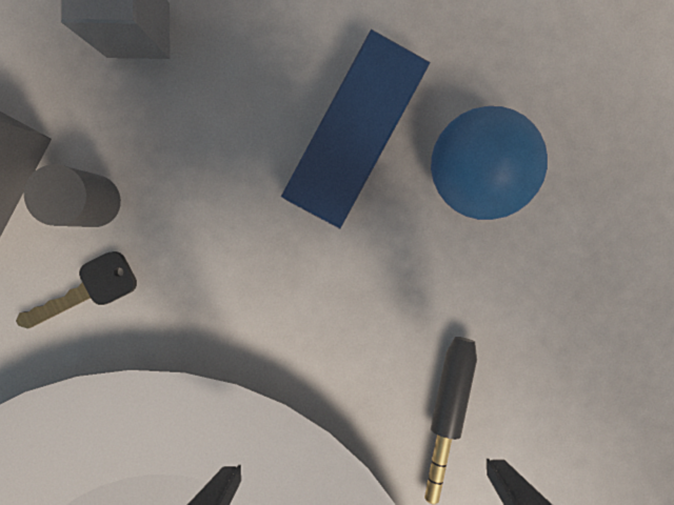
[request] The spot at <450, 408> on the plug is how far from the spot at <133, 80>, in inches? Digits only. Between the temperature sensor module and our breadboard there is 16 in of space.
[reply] 7.4
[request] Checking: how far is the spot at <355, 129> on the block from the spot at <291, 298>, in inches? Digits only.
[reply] 3
